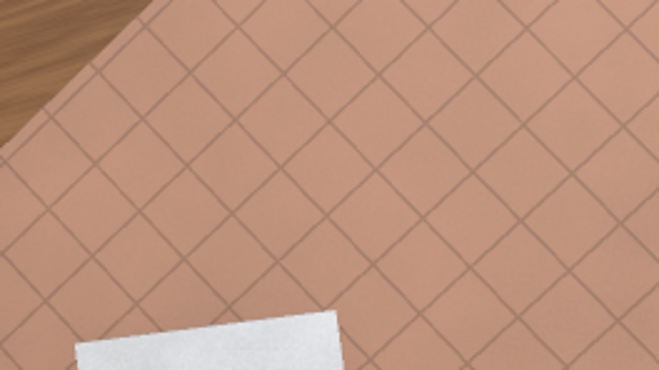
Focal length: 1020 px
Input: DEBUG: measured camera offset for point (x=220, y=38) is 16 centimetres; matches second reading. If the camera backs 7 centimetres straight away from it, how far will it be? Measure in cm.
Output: 23
